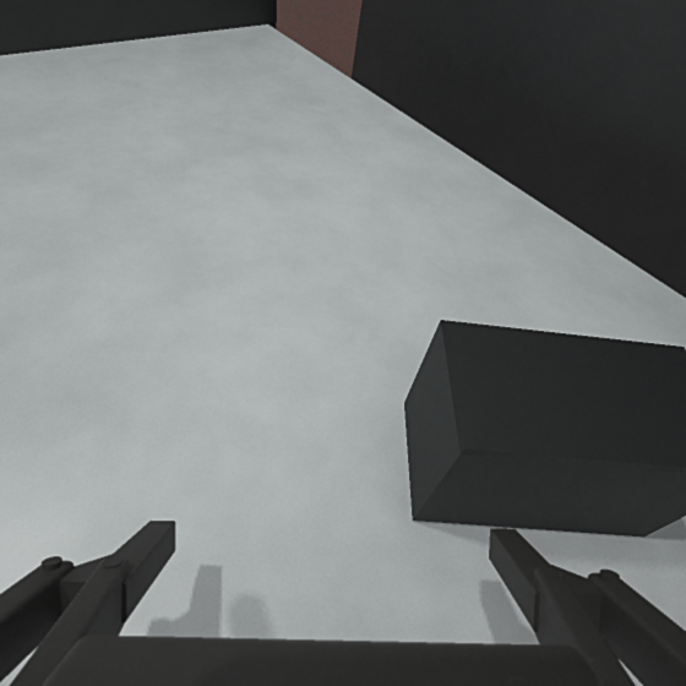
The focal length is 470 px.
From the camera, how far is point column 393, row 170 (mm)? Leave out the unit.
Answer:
397
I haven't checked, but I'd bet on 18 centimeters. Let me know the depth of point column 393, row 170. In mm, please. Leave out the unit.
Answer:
397
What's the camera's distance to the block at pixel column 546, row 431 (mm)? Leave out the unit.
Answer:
169
